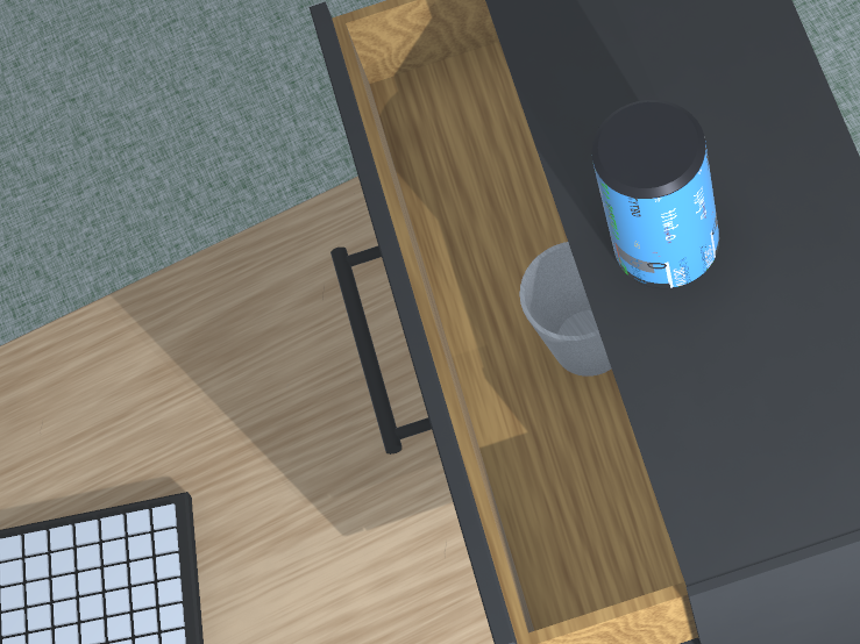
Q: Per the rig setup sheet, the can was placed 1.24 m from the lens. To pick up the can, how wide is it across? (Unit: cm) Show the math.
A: Distance from the camera = 124.0 cm (as stated)
Opposite edges: (603, 202), (711, 185)
Apparent size = √((711 − 603)² + (202 − 185)²) = 109 px
Focal length ≈ 2140 px
True size = distance from the camera × apparent size / focal length = 124.0 × 109 / 2140 = 6.3 cm
